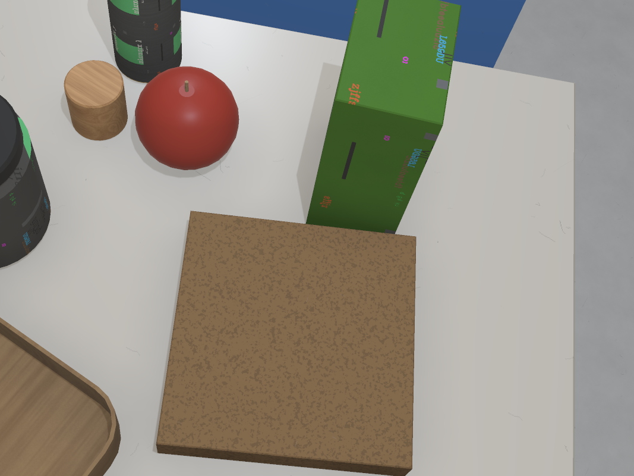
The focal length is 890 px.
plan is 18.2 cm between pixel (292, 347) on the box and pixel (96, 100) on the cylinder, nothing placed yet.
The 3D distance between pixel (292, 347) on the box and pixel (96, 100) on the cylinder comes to 22.8 cm.
